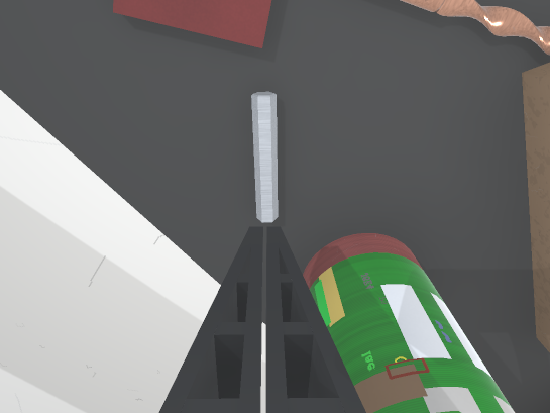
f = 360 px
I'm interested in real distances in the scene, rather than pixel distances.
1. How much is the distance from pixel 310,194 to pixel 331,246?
Around 2.8 centimeters.
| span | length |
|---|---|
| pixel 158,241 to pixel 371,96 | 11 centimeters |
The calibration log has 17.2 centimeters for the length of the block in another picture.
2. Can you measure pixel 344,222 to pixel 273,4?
9.2 centimeters
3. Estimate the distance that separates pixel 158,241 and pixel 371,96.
It's 11 centimeters.
